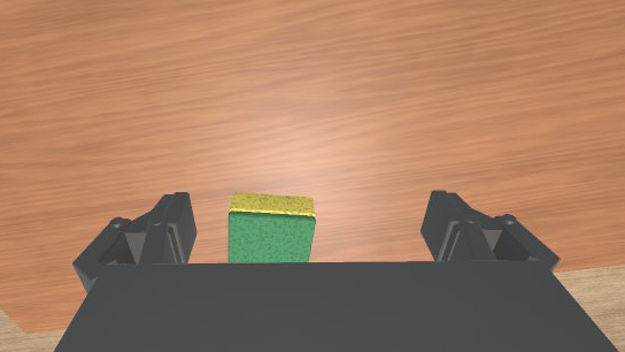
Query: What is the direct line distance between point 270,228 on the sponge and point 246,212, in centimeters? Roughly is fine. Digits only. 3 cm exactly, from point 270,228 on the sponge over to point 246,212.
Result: 3
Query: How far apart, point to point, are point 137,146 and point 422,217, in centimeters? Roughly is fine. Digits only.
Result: 33
